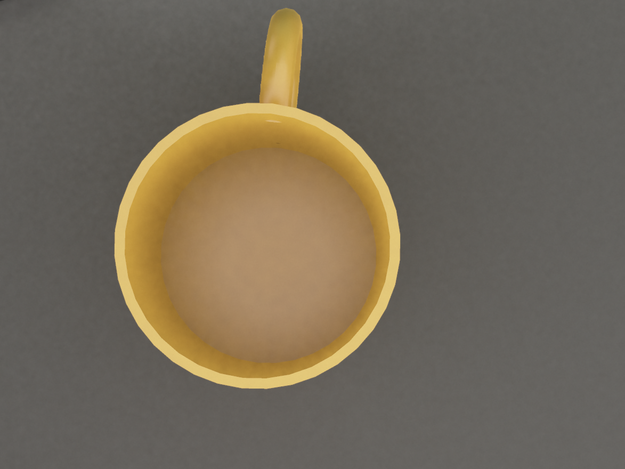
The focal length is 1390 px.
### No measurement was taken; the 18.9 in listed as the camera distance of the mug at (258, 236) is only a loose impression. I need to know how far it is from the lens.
19.6 in

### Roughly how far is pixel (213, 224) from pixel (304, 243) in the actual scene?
1.3 in

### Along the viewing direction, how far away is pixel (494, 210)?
19.8 in

